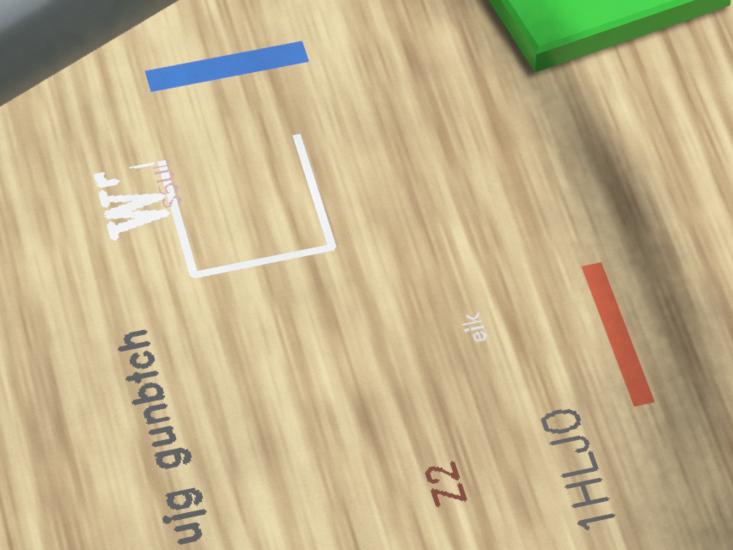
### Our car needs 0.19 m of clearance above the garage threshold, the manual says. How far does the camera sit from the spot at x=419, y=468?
approximately 1.285 m

